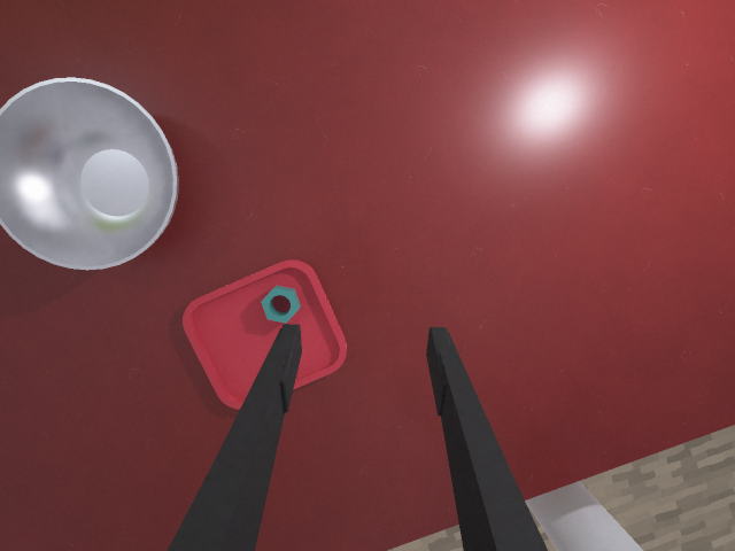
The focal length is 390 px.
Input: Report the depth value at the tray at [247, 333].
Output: The camera is 39.9 cm from the tray at [247, 333].
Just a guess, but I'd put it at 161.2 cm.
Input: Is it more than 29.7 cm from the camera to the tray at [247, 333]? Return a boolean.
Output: True
